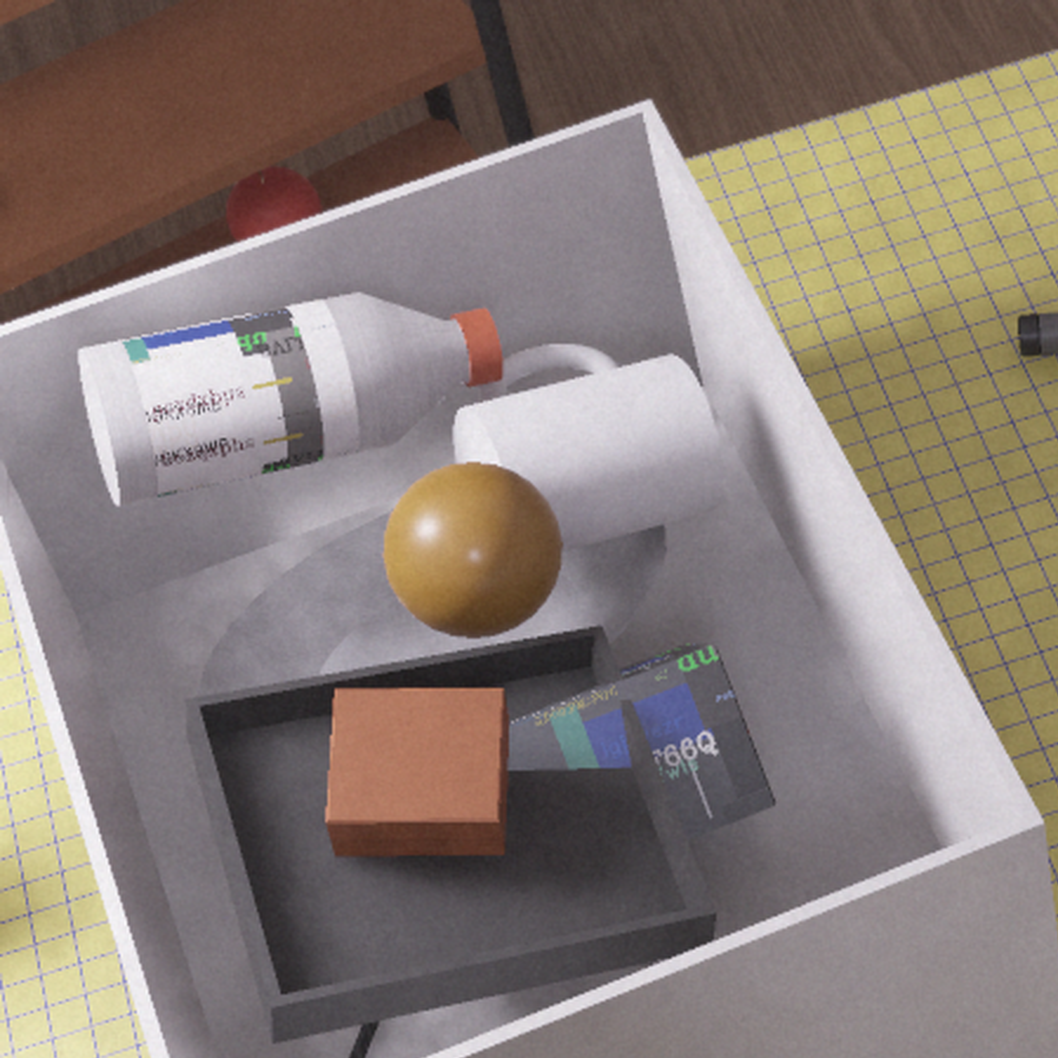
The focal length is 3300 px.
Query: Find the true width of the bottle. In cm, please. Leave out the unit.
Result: 6.1
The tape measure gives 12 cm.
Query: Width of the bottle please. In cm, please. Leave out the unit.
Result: 12
